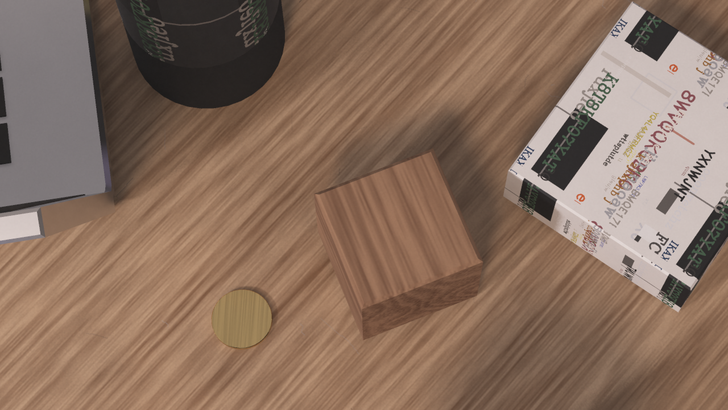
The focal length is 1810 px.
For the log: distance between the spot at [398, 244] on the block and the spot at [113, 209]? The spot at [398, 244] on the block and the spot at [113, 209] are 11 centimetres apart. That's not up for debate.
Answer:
11 centimetres
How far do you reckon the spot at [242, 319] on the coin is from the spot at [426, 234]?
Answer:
8 centimetres
